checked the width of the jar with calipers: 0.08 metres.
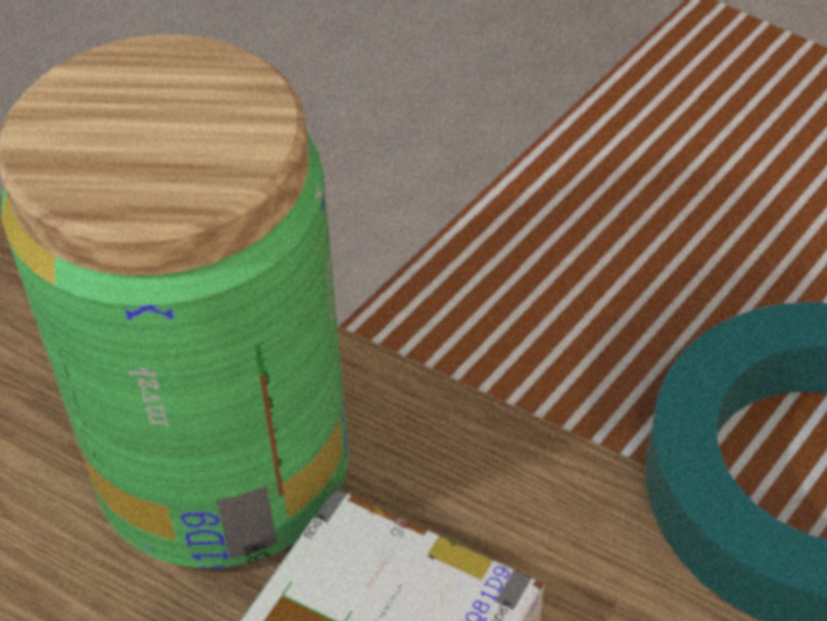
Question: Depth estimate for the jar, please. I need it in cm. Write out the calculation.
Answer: Actual size = 8.0 cm (from the question)
Edge pixels: (45, 347), (329, 252)
Apparent size = sqrt((329 - 45)^2 + (347 - 252)^2) = 299 px
Focal length ≈ 1410 px
Depth = focal length * actual size / apparent size = 1410 * 8.0 / 299 = 37.7 cm
